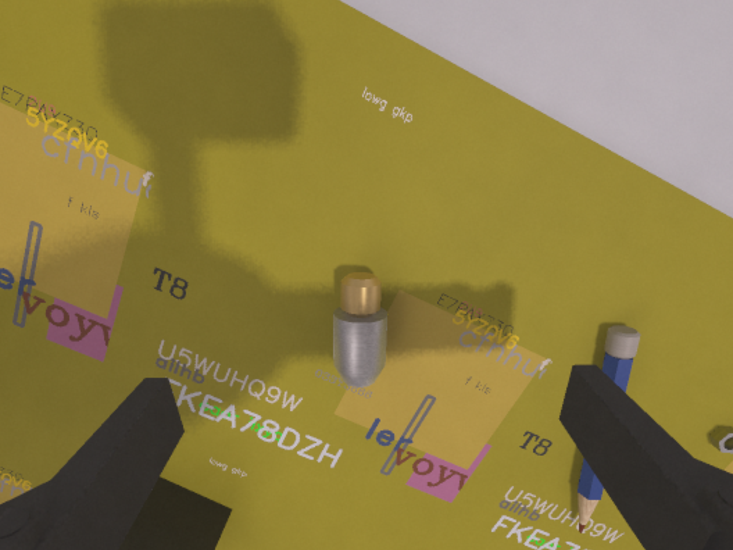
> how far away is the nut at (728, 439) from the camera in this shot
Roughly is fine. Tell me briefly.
Maybe 0.16 meters.
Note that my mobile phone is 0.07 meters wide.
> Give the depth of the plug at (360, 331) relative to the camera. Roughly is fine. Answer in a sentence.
The plug at (360, 331) sits about 0.13 meters away.
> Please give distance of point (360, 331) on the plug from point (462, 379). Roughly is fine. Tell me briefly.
Looks like 0.05 meters.
